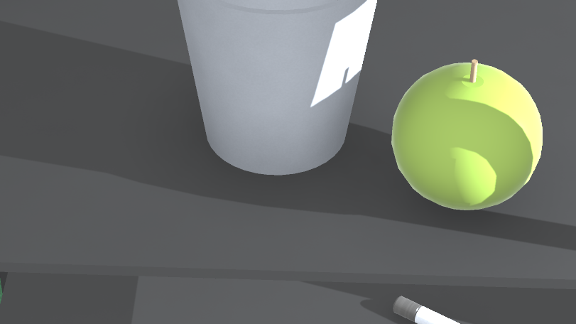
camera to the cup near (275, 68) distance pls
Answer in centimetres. 63.4
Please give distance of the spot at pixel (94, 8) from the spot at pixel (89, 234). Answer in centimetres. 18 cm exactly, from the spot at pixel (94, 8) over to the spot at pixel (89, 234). 18
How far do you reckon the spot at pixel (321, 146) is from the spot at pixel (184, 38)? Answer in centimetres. 12.7
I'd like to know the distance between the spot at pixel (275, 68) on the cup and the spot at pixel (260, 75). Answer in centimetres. 0.9
